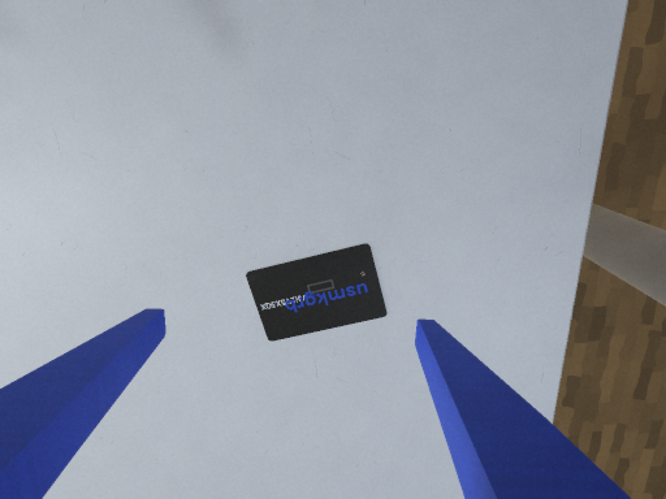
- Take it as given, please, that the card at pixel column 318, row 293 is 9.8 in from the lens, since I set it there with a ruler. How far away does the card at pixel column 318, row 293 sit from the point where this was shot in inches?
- 9.8 in.
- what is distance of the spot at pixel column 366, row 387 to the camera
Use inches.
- 10.5 in.
